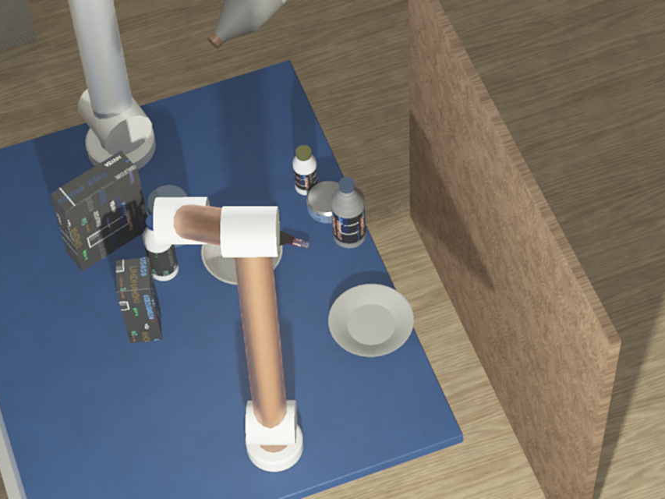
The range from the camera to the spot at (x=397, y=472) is 4.02 meters.
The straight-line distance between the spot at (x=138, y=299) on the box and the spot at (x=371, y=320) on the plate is 0.45 meters.
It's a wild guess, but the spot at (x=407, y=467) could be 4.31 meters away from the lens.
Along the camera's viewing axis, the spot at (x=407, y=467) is 4.03 meters out.
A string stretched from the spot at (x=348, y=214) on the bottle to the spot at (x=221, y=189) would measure 0.32 meters.
